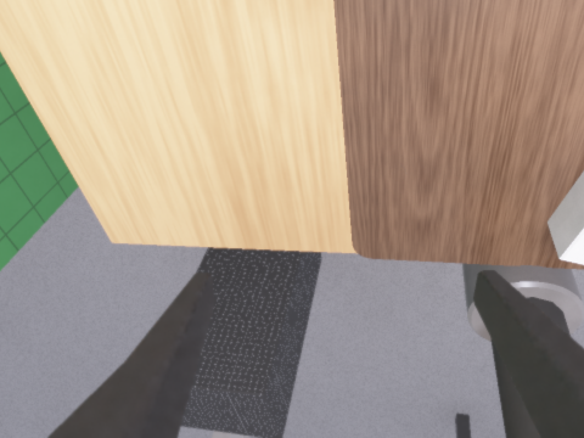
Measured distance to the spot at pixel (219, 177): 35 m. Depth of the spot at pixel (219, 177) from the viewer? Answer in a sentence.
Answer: Roughly 35 cm. The 35 m figure must have the wrong number or unit.
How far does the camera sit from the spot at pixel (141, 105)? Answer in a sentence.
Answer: I'd estimate 32 cm.
